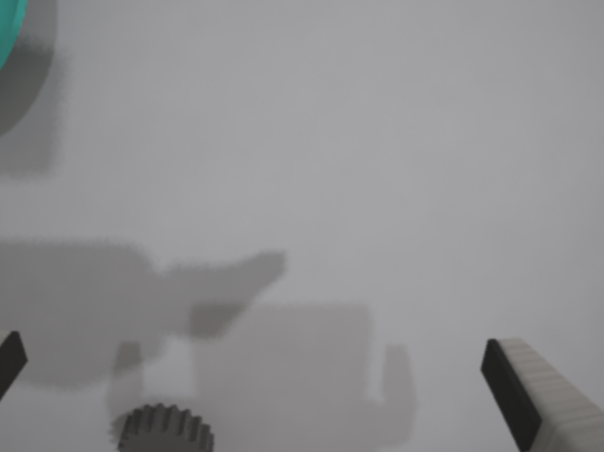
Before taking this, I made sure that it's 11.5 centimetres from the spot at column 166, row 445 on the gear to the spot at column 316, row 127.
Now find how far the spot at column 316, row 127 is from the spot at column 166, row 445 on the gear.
11.5 centimetres
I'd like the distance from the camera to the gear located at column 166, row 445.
About 15.1 centimetres
